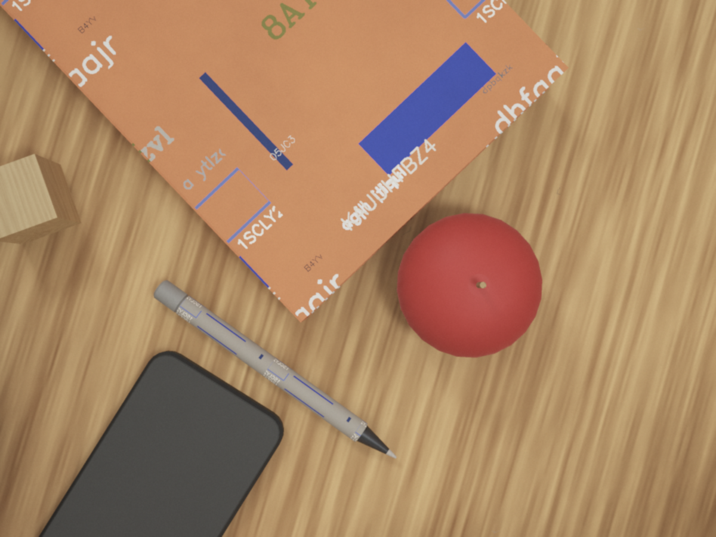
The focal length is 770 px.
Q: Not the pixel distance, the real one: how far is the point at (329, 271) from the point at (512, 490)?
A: Straight line: 139 mm.
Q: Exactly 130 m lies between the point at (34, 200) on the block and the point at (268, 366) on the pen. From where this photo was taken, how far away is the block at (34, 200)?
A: The camera is 342 mm from the block at (34, 200).
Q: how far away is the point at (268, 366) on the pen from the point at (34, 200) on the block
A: About 128 mm, going by the photo. Is 130 m a typo?
